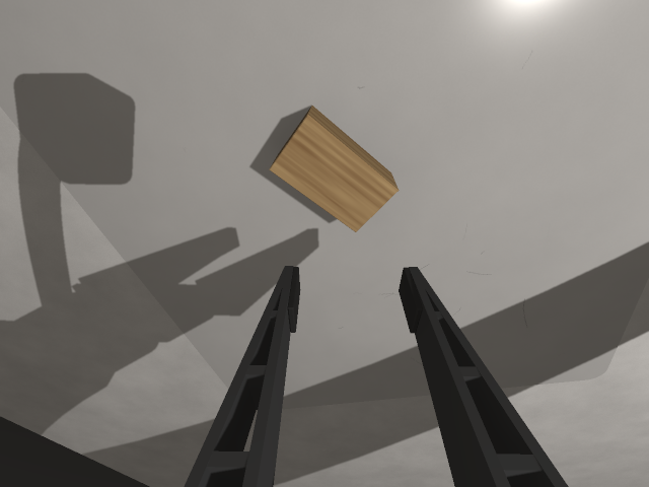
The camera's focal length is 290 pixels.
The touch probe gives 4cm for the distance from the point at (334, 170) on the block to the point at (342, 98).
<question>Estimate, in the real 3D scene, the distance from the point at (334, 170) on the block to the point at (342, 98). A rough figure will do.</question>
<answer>4cm</answer>
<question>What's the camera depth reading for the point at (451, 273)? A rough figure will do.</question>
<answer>22cm</answer>
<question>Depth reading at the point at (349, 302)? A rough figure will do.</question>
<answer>24cm</answer>
